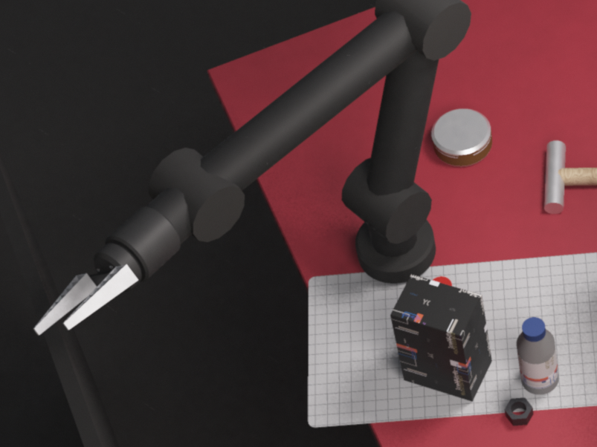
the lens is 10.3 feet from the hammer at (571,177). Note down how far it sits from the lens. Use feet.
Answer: 10.3
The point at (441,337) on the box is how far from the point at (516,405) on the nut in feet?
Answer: 0.5
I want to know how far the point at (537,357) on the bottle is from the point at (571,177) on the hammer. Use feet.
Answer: 1.1
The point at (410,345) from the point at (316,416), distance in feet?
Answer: 0.6
